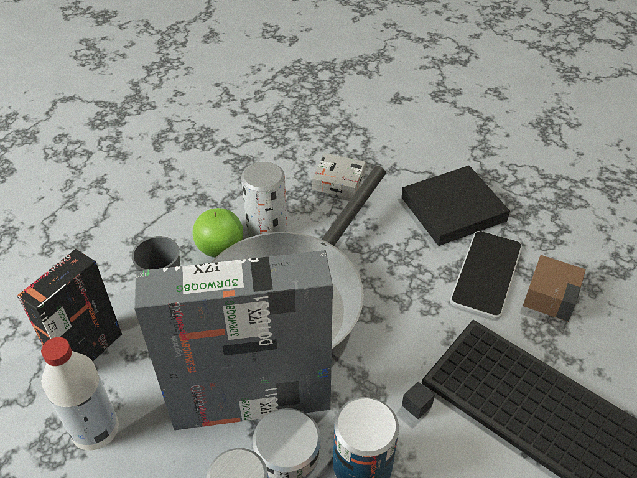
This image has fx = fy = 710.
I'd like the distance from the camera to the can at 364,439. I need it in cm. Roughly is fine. approximately 80cm
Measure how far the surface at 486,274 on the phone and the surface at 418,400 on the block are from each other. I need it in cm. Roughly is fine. approximately 26cm
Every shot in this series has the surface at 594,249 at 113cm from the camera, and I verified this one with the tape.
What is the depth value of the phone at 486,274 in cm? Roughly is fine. approximately 109cm
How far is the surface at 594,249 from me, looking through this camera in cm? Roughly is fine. 113cm
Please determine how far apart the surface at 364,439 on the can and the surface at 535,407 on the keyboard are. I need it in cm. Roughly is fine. approximately 26cm
